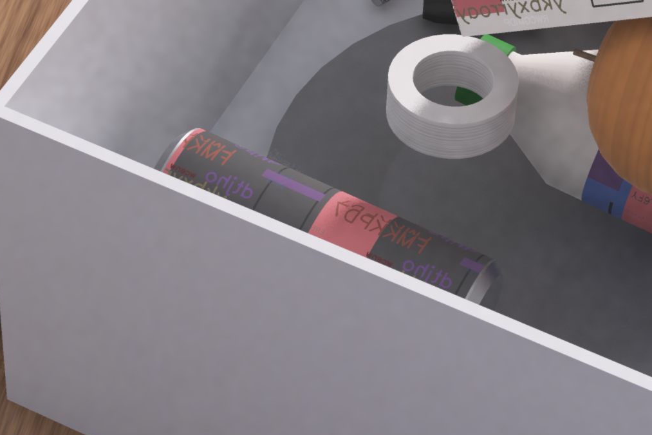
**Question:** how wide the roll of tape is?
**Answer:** Roughly 5 cm.

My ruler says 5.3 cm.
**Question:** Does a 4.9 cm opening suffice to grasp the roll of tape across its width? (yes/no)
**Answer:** no

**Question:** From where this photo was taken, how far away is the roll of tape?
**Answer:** Depth: 104.3 cm.

